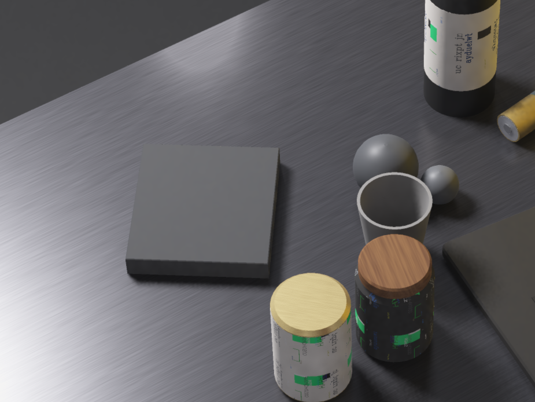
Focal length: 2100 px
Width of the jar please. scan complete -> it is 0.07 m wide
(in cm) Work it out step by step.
Real span = 7.0 cm (as stated)
Answer: 7.0 cm
